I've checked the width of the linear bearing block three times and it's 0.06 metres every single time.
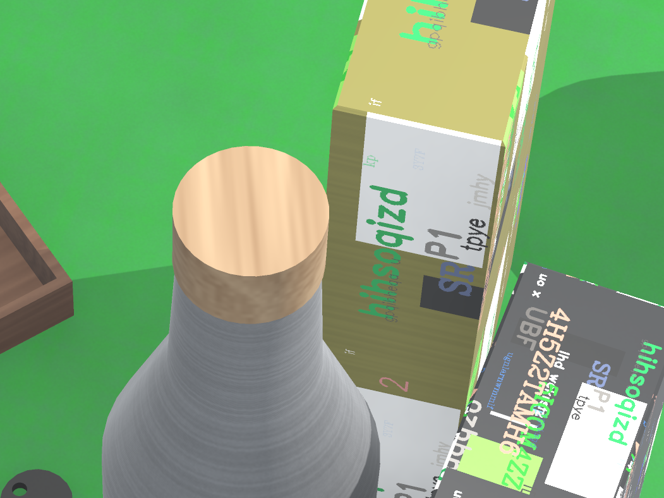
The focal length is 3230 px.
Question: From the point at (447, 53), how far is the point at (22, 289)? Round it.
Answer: 0.21 metres.

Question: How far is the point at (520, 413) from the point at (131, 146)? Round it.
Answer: 0.26 metres.

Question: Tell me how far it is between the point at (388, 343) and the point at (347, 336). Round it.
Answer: 0.01 metres.

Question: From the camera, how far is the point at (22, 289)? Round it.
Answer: 0.87 metres.

